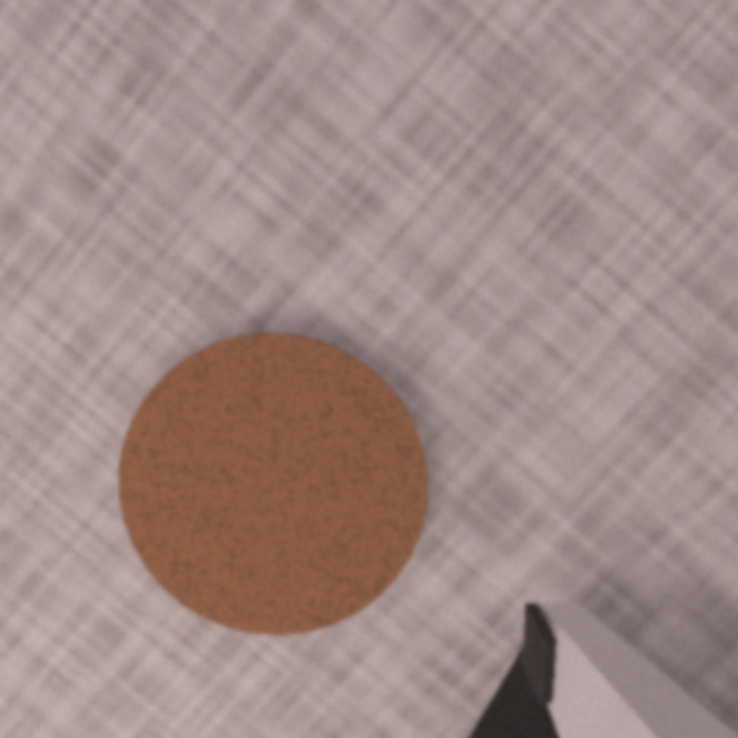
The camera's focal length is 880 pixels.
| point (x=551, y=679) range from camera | 15.1 cm |
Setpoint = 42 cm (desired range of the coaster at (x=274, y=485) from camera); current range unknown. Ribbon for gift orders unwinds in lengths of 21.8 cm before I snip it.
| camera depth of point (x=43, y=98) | 25 cm |
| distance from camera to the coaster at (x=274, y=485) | 26.5 cm |
